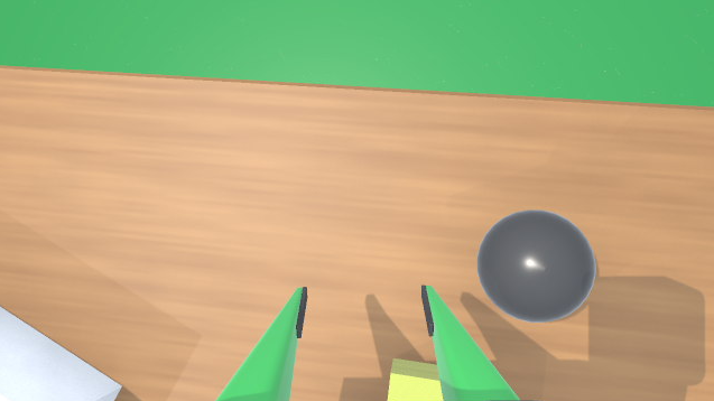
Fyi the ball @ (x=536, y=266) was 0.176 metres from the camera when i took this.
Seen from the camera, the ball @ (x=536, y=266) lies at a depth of 0.176 metres.
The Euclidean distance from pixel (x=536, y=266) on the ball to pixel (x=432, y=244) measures 0.055 metres.
